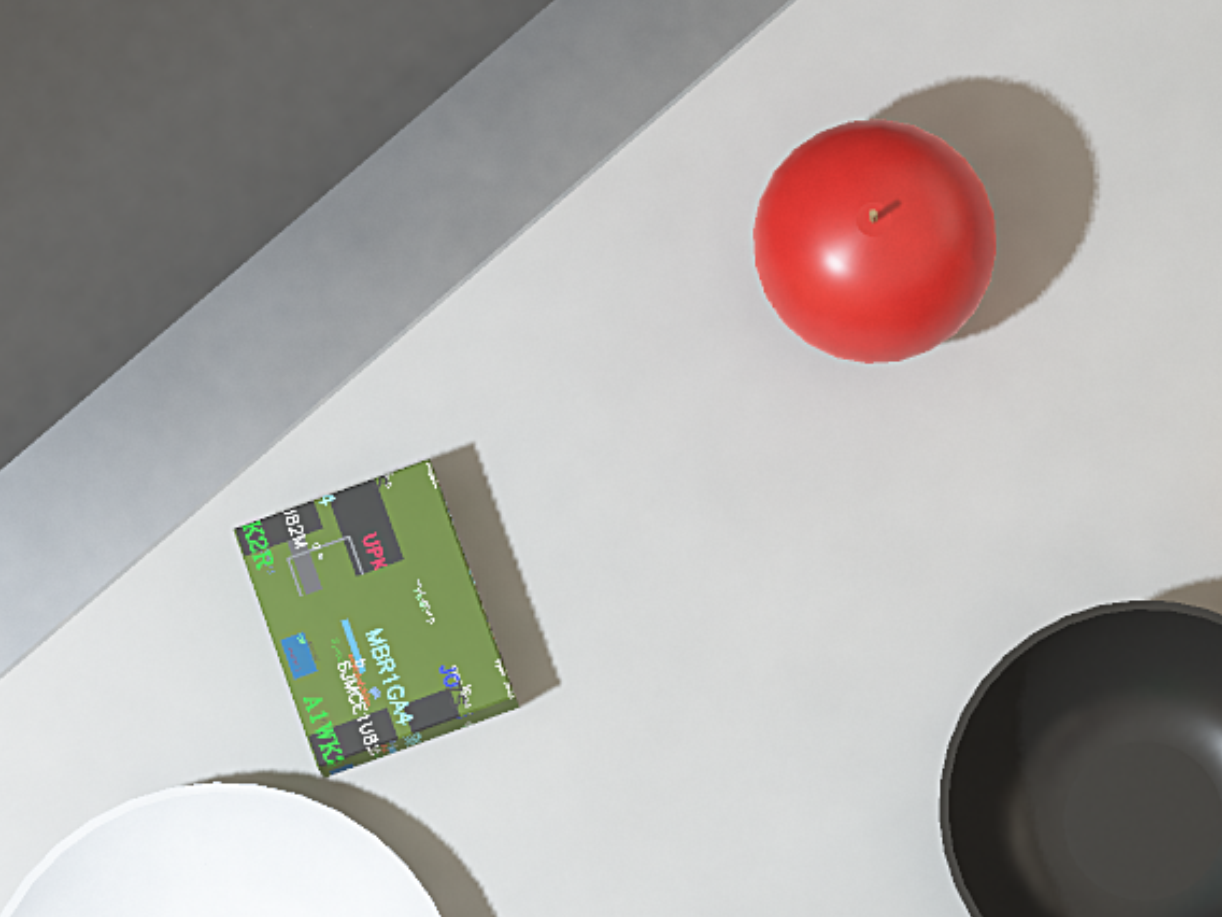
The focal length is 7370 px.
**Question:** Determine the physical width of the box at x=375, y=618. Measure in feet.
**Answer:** 0.2

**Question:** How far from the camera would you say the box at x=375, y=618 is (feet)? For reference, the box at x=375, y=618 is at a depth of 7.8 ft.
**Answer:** 7.8

